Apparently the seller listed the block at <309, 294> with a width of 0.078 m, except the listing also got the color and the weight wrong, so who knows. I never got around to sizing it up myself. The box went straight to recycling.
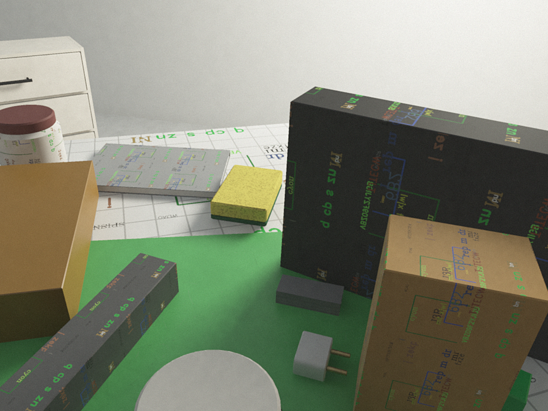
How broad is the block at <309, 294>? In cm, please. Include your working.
Distance from the camera ≈ 46.2 cm
Opposite edges: (306, 309), (312, 280)
Size in the image = sqrt((312 - 306)^2 + (309 - 280)^2) = 30 px
Focal length ≈ 460 px
True size = distance from the camera * size in the image / focal length = 46.2 * 30 / 460 = 3.0 cm
